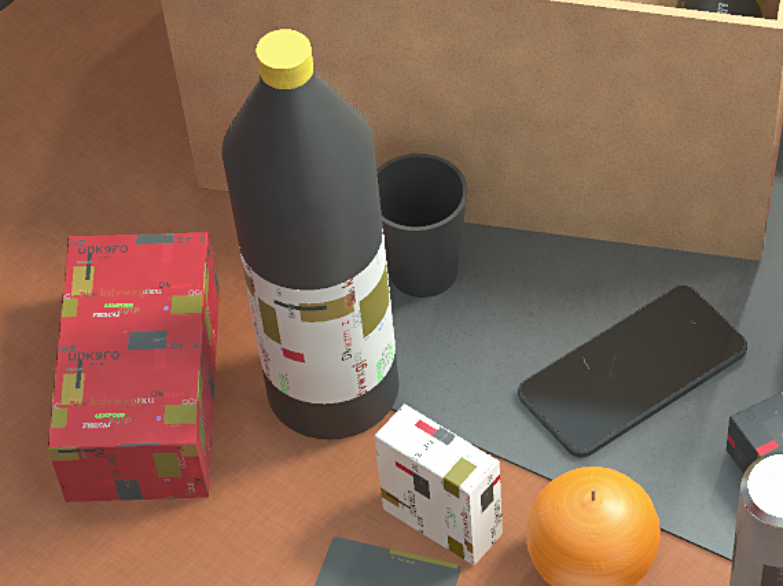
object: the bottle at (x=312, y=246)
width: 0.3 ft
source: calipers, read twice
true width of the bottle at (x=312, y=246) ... 0.3 ft.
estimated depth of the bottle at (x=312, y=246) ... 4.7 ft.
